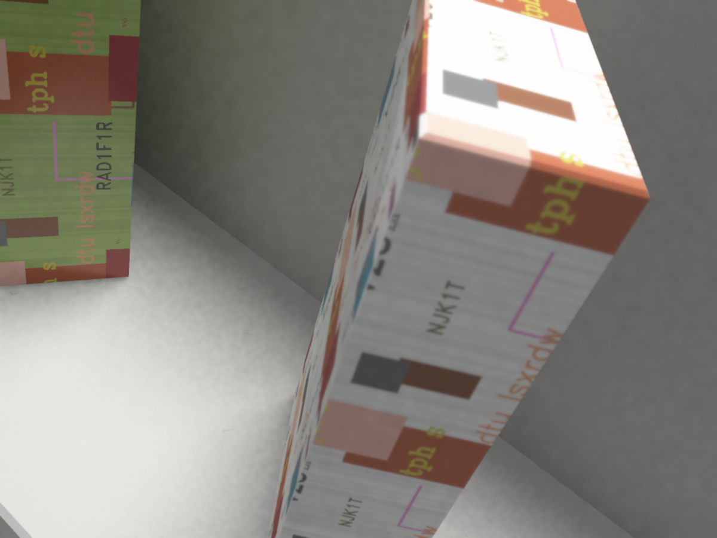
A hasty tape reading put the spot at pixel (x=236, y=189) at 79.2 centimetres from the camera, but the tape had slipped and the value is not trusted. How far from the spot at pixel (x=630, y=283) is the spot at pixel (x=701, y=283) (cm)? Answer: 2.1
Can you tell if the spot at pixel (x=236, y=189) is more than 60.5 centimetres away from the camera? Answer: Nope
